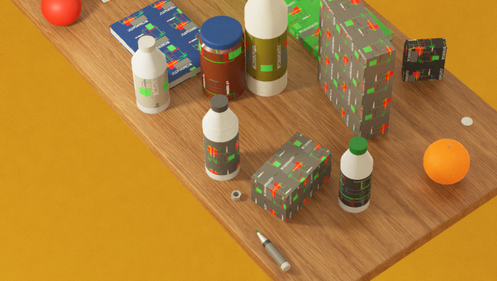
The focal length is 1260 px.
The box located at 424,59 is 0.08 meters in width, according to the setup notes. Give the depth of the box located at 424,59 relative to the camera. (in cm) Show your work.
Real size ~ 8.0 cm, as given
Edges: (402, 60), (444, 58)
Size in the image = sqrt((444 - 402)**2 + (60 - 58)**2) = 42 px
Depth = focal length * real size / size in the image = 1260 * 8.0 / 42 = 240.0 cm
